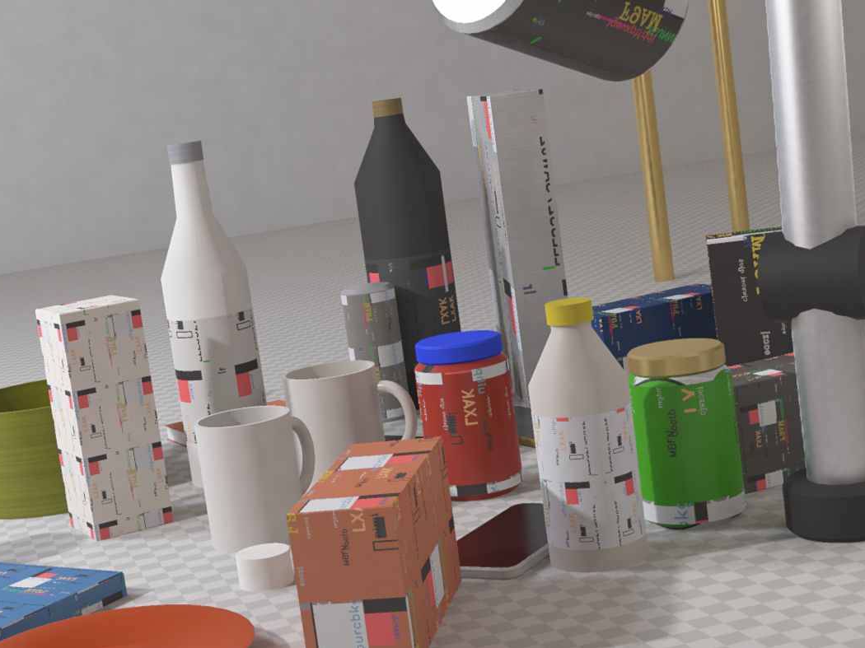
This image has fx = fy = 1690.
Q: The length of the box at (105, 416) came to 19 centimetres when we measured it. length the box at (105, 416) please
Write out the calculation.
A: True size = 19.0 cm, as given
So the length is 19.0 cm.
